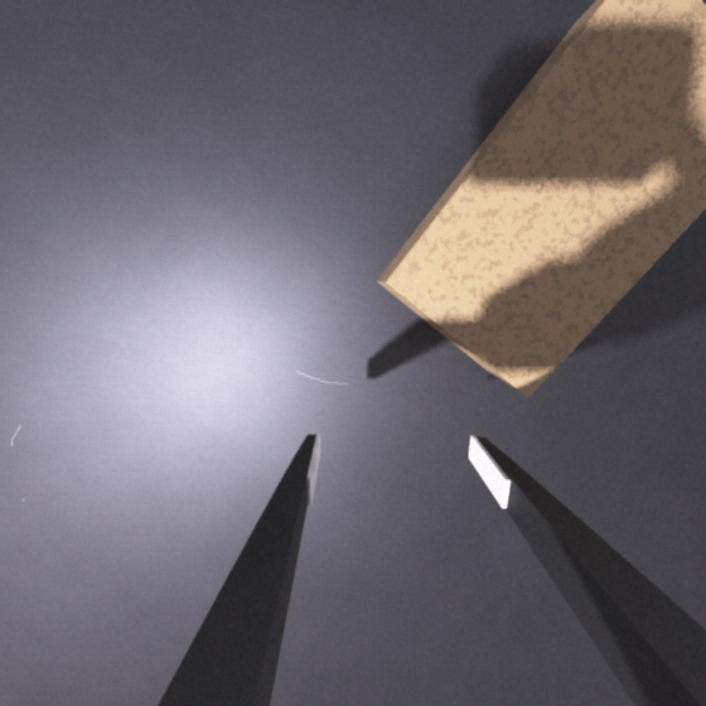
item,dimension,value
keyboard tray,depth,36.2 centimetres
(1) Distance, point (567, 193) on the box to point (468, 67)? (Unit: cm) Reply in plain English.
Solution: Around 8.6 centimetres, point to point.
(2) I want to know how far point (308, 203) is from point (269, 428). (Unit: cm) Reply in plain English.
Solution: About 13.4 centimetres.
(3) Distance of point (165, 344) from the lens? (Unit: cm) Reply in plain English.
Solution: Maybe 18.6 centimetres.
